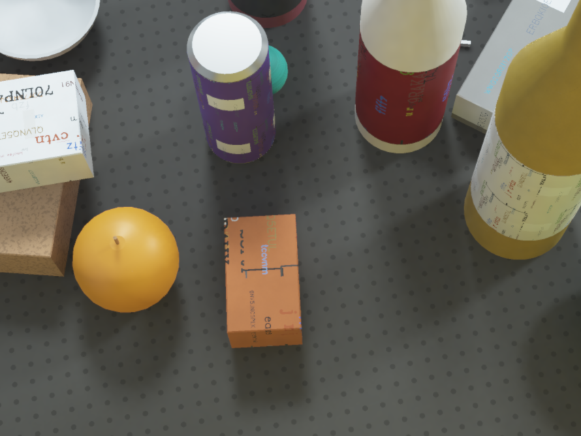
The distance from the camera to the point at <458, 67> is 0.833 meters.
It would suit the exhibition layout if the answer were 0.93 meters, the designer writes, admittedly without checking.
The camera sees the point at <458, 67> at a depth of 0.833 meters.
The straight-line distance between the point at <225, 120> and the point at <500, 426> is 0.282 meters.
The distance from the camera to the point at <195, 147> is 0.814 meters.
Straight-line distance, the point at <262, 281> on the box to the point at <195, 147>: 0.139 meters.
